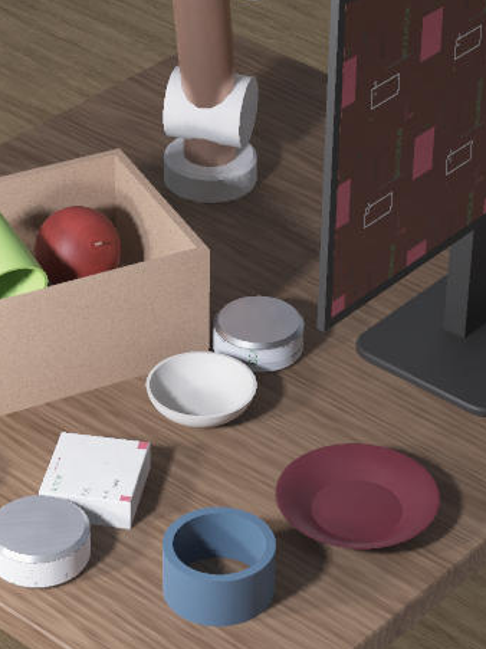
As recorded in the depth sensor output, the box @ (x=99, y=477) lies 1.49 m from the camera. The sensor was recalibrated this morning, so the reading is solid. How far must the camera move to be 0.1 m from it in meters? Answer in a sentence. That would be 1.39 m.
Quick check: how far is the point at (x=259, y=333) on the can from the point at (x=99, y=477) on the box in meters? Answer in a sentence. It comes to 0.19 m.
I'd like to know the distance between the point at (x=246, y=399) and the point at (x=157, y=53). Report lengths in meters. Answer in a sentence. I get 1.87 m.
